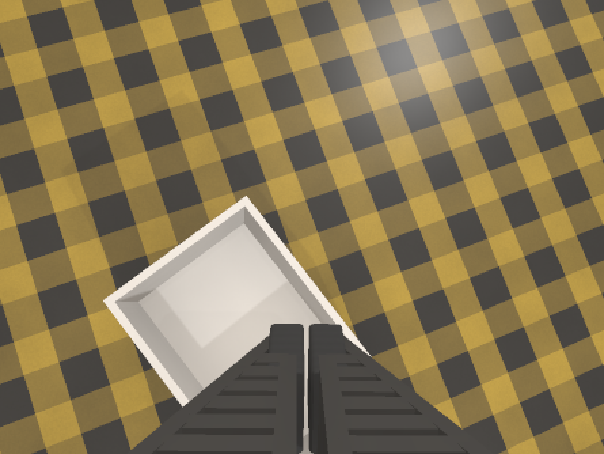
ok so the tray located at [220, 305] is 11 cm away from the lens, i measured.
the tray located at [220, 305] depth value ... 11 cm
